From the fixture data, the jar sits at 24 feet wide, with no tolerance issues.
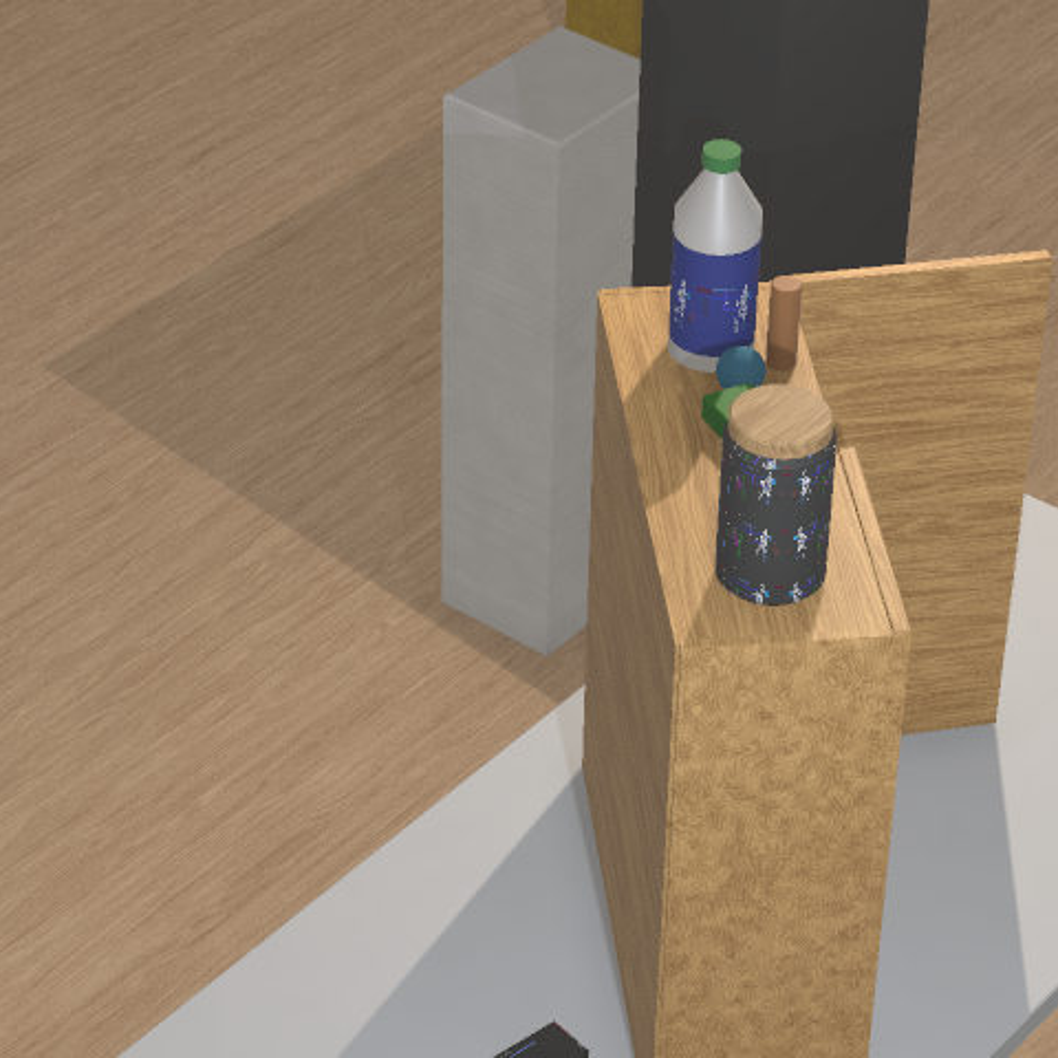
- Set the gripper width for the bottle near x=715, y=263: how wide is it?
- about 0.2 feet
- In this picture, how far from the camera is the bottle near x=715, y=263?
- about 9.3 feet
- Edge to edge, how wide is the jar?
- 24 feet can't be right. It looks like about 0.3 feet.
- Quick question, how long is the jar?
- about 0.5 feet
